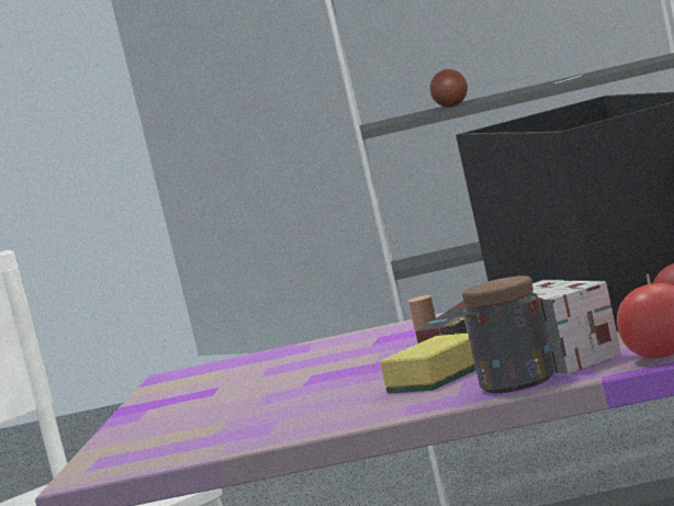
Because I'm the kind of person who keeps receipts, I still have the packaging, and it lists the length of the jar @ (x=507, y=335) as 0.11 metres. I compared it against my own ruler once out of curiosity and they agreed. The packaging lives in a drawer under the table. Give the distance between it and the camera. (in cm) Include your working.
Physical size ≈ 11.0 cm (as stated)
Edges: (495, 280), (519, 390)
Size in pixels = √((519 − 495)² + (390 − 280)²) = 113 px
Focal length ≈ 2300 px
Depth = focal length × physical size / size in pixels = 2300 × 11.0 / 113 = 223.9 cm
